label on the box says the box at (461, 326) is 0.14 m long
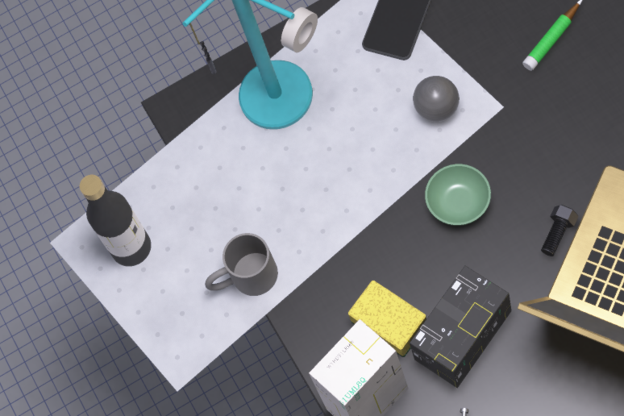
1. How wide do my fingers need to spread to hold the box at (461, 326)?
Around 0.09 m.
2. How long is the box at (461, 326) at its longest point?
0.14 m.
